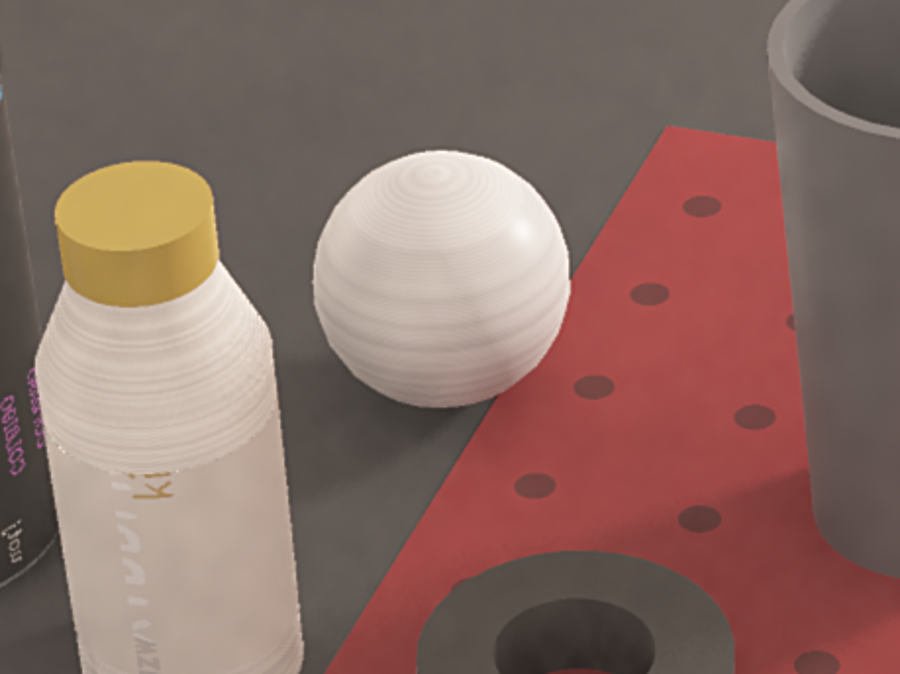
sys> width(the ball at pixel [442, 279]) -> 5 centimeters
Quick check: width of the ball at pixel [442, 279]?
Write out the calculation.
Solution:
Physical size ≈ 5.0 cm (given)
No estimate is needed, so the answer is 5.0 cm.
